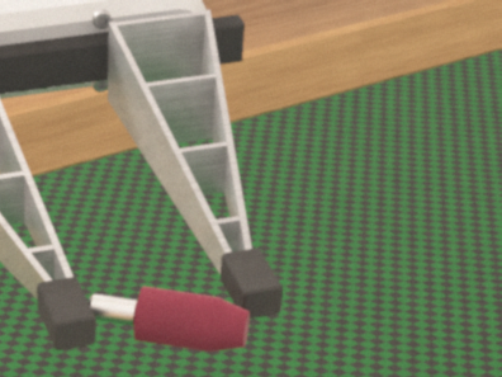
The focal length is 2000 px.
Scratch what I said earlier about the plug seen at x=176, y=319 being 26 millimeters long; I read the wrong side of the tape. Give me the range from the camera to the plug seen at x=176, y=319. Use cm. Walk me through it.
Physical span ≈ 3.4 cm
Opposite edges: (90, 306), (247, 329)
Span in pixels = √((247 - 90)² + (329 - 306)²) = 159 px
Depth = focal length · physical span / span in pixels = 2000 · 3.4 / 159 = 42.8 cm
